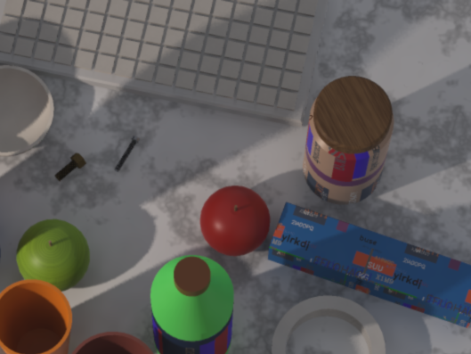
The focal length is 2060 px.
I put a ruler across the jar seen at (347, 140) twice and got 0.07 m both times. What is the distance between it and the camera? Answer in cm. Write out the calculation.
Real span ≈ 7.0 cm (your figure)
Edges: (307, 134), (389, 146)
Span in the image = √((389 − 307)² + (146 − 134)²) = 83 px
Depth = focal length × real span ÷ span in the image = 2060 × 7.0 ÷ 83 = 173.7 cm
